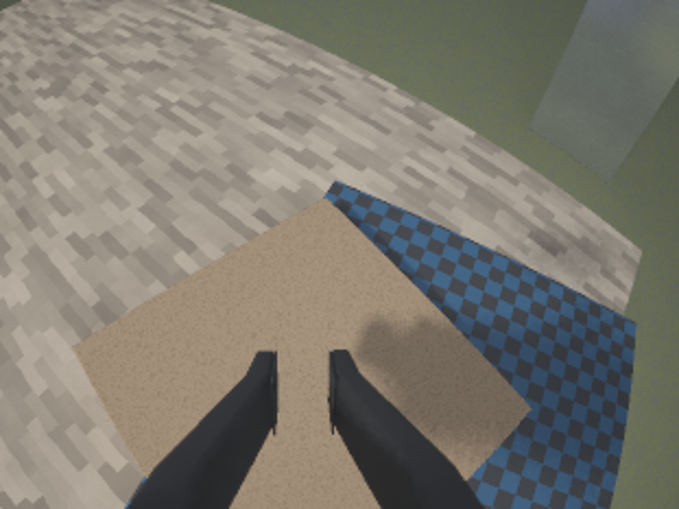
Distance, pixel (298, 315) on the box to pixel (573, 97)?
165.4 cm

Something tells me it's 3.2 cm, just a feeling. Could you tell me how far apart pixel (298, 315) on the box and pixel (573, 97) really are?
165.4 cm

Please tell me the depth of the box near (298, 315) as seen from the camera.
25.9 cm

